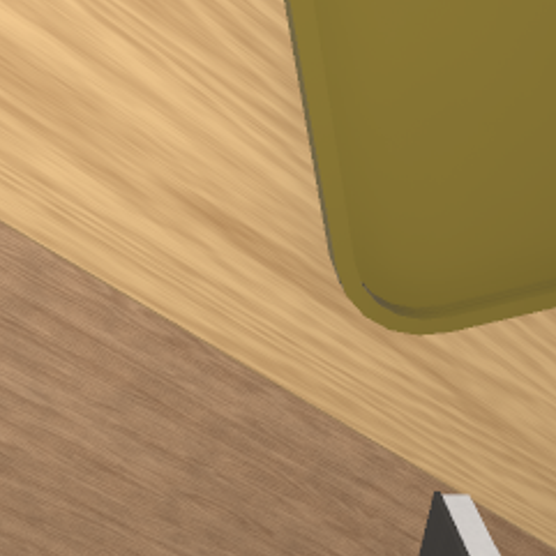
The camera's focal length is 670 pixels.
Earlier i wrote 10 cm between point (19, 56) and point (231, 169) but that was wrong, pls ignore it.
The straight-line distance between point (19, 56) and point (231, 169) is 8 cm.
